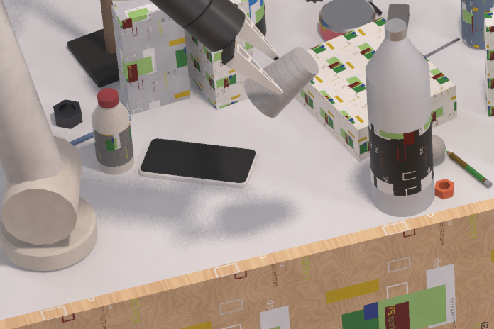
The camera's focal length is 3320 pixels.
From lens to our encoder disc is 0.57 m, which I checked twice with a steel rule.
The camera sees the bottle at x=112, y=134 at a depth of 4.7 m.
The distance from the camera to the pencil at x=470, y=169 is 4.7 m.
